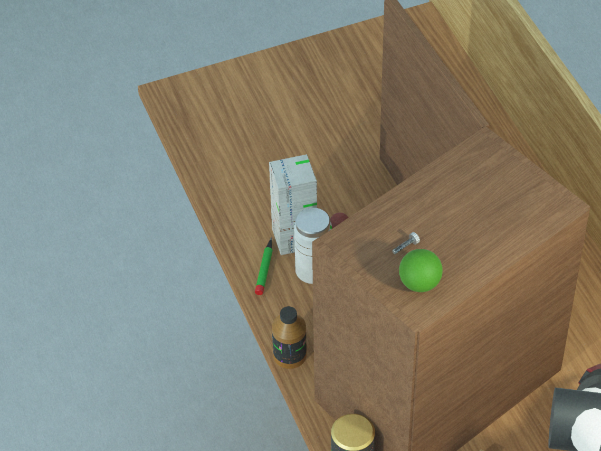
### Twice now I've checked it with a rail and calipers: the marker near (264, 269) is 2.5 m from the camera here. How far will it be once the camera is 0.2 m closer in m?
2.3 m

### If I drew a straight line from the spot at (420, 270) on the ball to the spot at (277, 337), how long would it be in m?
0.41 m

